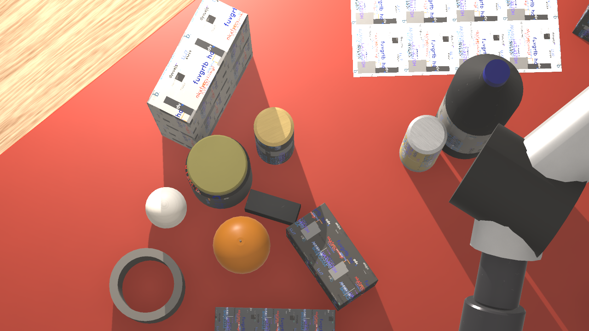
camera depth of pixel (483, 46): 187 centimetres.
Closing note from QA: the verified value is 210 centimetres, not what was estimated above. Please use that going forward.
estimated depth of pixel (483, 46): 210 centimetres.
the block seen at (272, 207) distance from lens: 202 centimetres.
